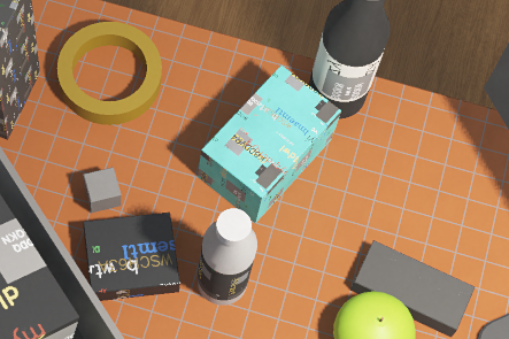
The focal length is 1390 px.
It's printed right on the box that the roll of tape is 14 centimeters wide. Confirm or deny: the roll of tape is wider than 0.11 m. Yes
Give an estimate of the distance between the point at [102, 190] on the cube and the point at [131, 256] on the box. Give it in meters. 0.1 m
